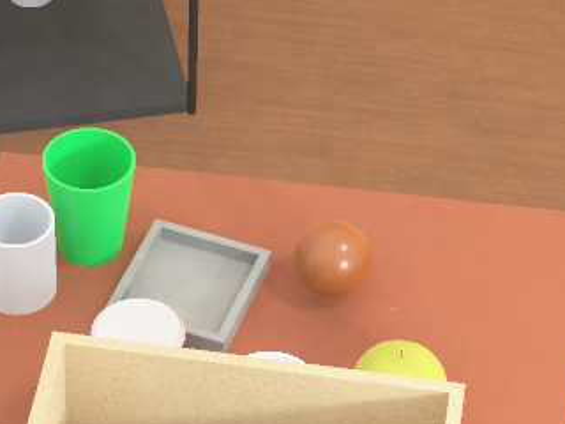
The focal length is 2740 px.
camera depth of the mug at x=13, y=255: 2.25 metres
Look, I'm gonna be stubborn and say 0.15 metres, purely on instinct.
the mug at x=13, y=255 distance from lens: 2.25 metres
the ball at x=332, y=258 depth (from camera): 2.28 metres
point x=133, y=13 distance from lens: 3.66 metres
